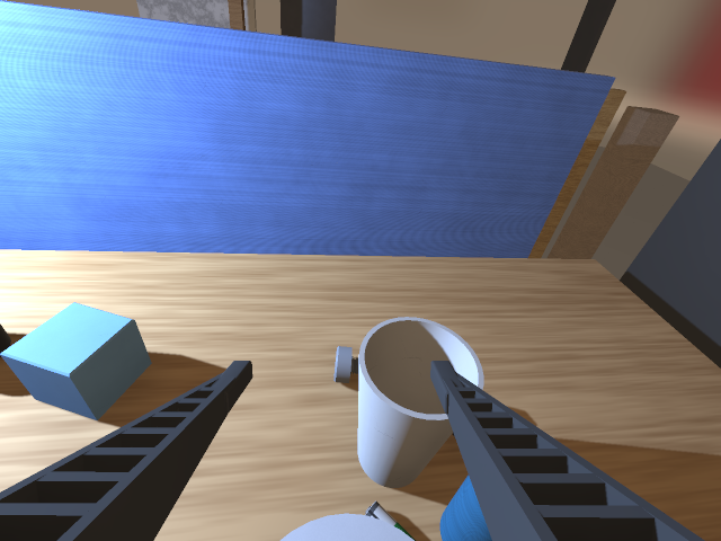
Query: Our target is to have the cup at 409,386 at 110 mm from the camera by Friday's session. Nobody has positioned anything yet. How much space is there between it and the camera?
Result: 251 mm.
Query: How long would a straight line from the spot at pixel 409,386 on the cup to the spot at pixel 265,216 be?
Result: 410 mm.
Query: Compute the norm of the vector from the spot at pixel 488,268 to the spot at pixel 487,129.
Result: 223 mm.
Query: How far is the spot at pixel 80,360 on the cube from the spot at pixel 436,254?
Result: 555 mm.
